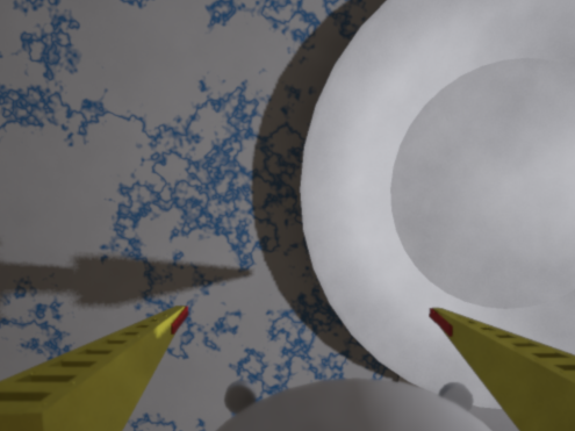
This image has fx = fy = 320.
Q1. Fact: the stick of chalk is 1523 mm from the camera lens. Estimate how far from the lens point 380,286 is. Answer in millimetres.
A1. 197

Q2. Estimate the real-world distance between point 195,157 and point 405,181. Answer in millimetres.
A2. 134

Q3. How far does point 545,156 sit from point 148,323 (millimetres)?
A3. 235

